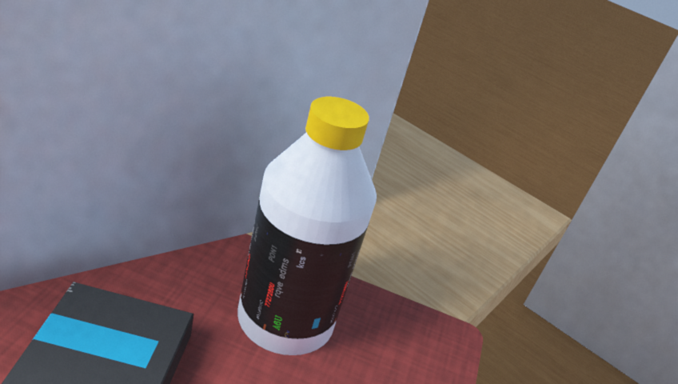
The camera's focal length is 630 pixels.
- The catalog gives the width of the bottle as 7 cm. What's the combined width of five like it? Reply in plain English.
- That comes to 35 cm.
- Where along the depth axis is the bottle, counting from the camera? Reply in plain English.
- 38 cm.
